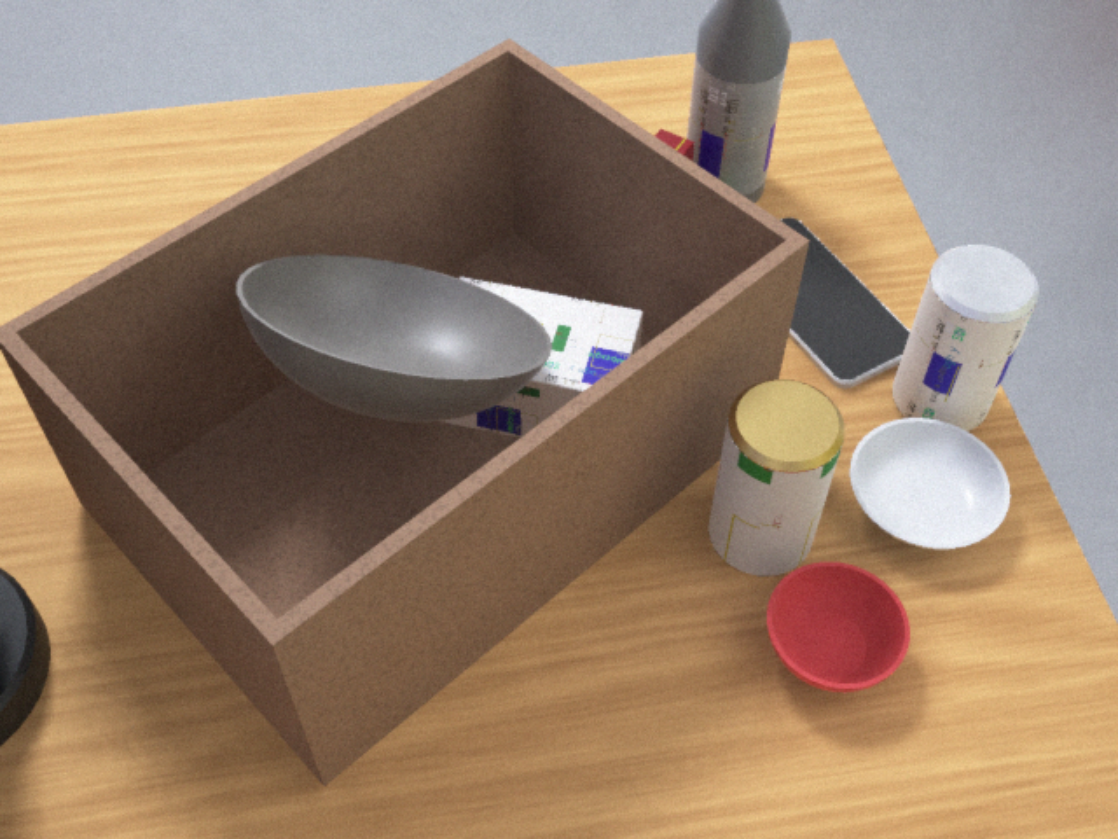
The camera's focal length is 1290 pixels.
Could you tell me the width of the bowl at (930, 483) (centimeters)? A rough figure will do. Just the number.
10

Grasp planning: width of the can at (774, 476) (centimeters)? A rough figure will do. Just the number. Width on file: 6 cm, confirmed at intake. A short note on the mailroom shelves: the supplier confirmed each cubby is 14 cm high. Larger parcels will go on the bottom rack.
6

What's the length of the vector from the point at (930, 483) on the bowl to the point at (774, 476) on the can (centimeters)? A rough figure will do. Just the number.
17

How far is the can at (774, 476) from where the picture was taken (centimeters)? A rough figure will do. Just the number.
69

